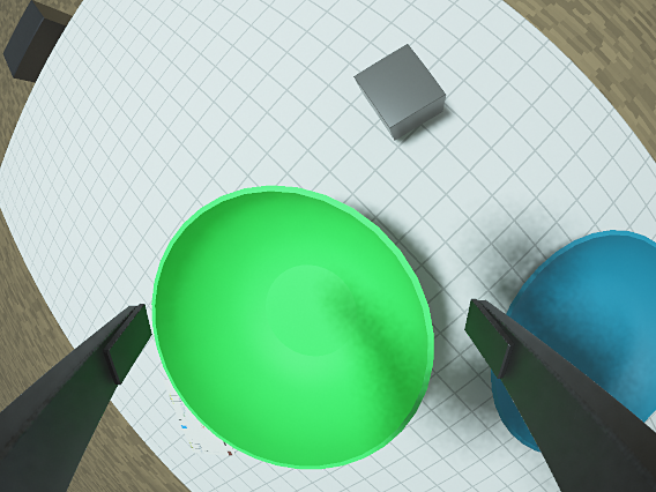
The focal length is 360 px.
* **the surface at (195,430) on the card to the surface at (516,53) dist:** 416 millimetres
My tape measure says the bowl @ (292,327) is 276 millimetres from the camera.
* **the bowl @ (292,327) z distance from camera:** 276 millimetres
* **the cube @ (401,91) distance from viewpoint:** 202 millimetres
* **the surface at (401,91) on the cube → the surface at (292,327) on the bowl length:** 189 millimetres
